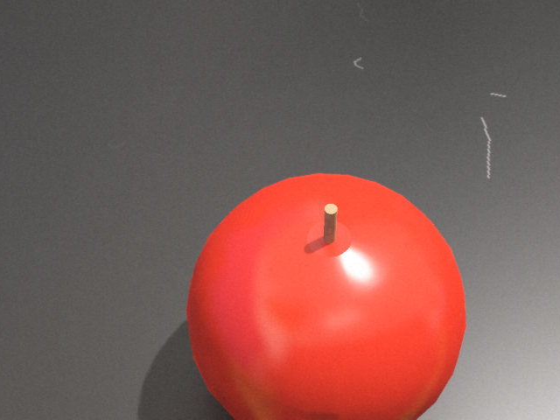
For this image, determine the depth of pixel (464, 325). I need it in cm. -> 19.3 centimeters
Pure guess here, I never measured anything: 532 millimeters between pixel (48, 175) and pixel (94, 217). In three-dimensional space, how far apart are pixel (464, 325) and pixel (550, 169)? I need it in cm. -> 9.2 centimeters
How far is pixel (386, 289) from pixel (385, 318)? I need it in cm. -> 0.6 centimeters
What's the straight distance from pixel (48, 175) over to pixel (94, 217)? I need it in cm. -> 2.2 centimeters
